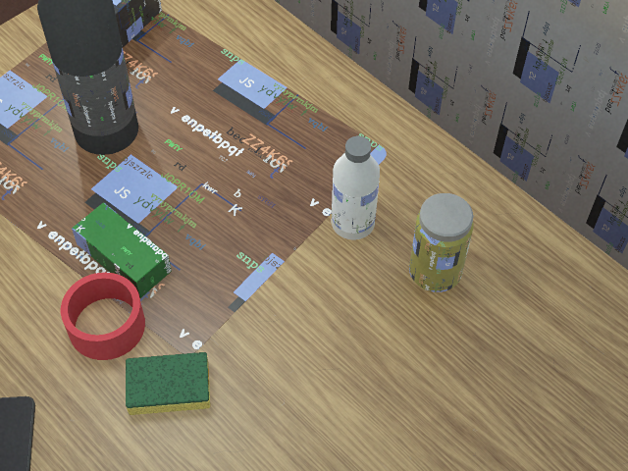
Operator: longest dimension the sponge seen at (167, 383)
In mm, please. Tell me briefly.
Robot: Somewhere around 93 millimeters.
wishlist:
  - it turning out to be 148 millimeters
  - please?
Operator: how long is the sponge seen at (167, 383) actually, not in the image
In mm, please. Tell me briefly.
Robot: Roughly 93 millimeters at its longest.
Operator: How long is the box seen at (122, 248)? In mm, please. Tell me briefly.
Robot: Estimated 124 millimeters.
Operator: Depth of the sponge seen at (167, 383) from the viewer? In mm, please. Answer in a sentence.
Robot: It's 1178 millimeters away.
